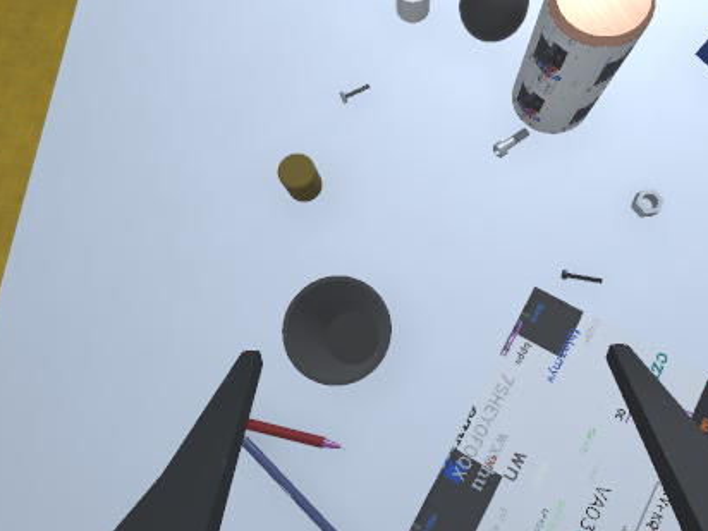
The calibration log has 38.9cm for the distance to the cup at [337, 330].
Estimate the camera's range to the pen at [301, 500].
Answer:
36.4cm from the camera.
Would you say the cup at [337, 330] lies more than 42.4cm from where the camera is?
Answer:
nope
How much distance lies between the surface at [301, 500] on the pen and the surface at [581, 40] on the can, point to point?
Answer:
Straight line: 36.2cm.
